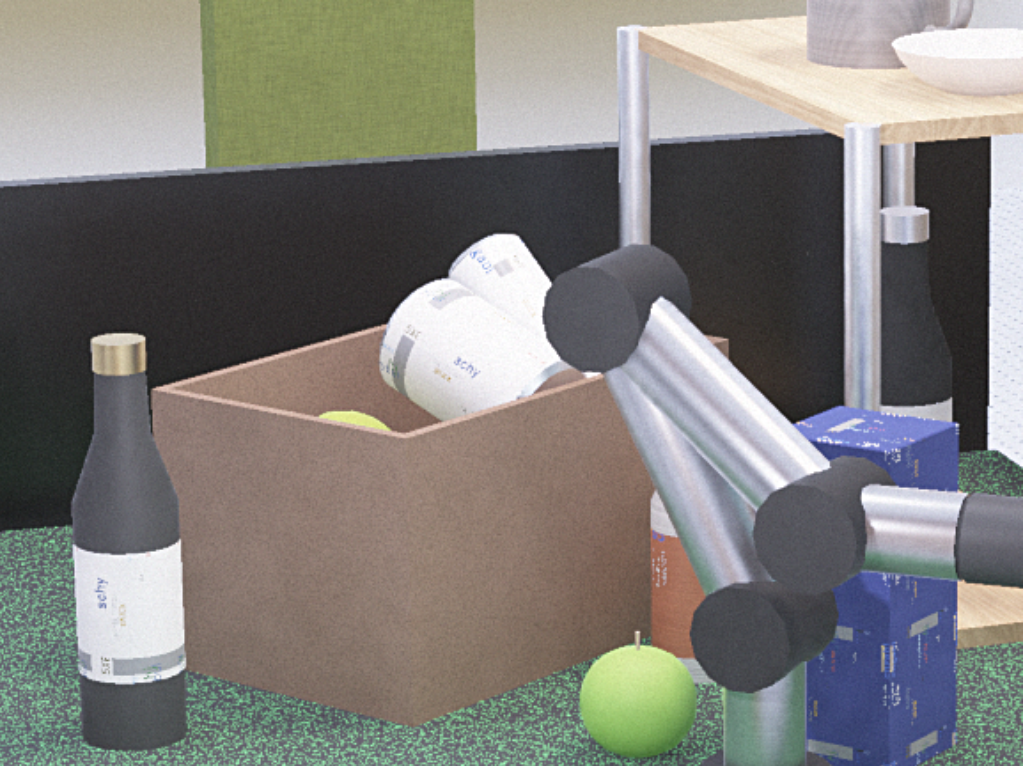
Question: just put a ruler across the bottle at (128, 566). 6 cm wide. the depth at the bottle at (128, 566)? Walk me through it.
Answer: Real size: about 6.0 cm (as stated)
Endpoints: (73, 544), (179, 539)
Size in the image = sqrt((179 - 73)^2 + (544 - 539)^2) = 106 px
Focal length: about 4250 px
Distance from the camera = focal length * real size / size in the image = 4250 * 6.0 / 106 = 240.6 cm
